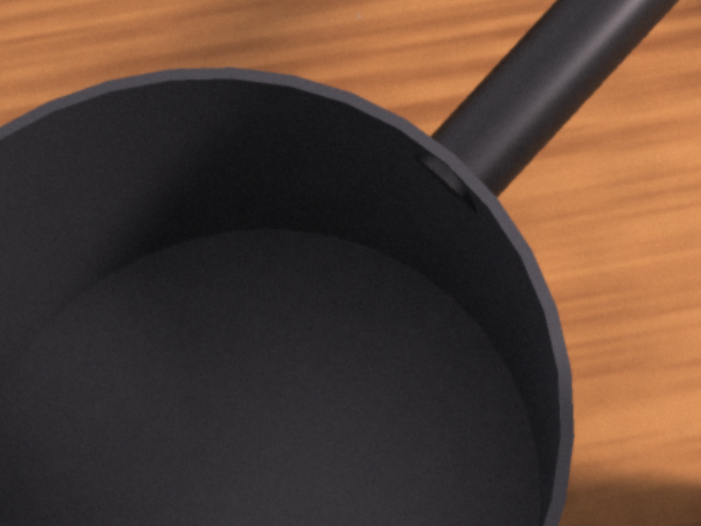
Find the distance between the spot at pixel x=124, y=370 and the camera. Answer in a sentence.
The spot at pixel x=124, y=370 is at a depth of 43.5 centimetres.
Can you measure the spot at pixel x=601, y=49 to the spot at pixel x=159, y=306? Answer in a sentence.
In the real scene, the spot at pixel x=601, y=49 and the spot at pixel x=159, y=306 are separated by 15.8 centimetres, point to point.
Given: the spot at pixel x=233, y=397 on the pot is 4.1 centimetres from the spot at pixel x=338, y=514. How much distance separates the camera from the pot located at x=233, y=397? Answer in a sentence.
Along the camera's viewing axis, the pot located at x=233, y=397 is 39 centimetres out.
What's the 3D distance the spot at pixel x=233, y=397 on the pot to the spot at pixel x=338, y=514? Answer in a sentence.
The 3D distance between the spot at pixel x=233, y=397 on the pot and the spot at pixel x=338, y=514 comes to 4.1 centimetres.
